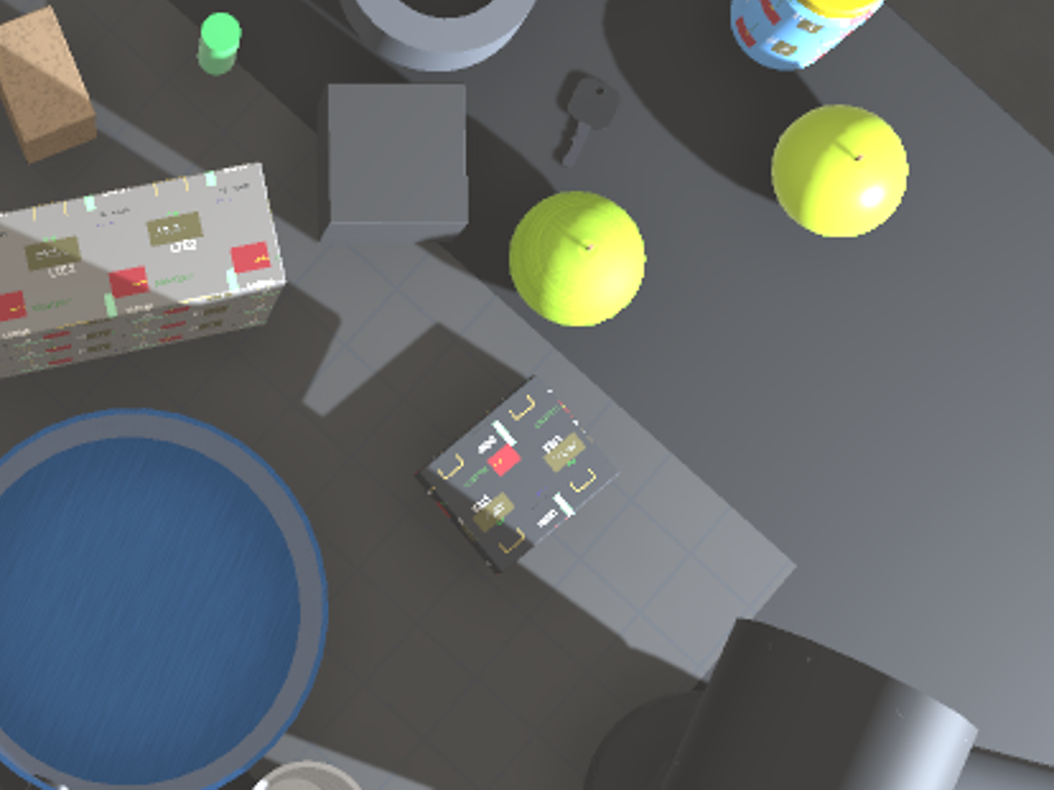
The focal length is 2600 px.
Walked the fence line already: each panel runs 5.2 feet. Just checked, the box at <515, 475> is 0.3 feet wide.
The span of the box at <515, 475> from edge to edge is 0.3 feet.
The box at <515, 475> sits 5 feet from the camera.
